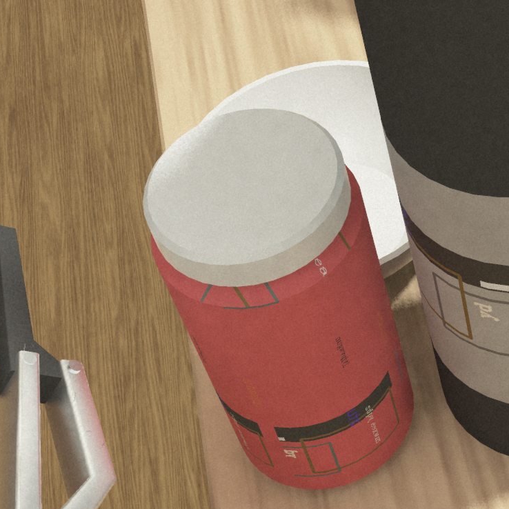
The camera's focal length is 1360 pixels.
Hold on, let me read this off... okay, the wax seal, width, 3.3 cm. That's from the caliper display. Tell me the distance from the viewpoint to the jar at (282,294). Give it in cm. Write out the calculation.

True span ≈ 6.8 cm
Endpoints: (185, 325), (382, 274)
Apparent span = √((382 − 185)² + (325 − 274)²) = 203 px
Depth = focal length × true span / apparent span = 1360 × 6.8 / 203 = 45.6 cm
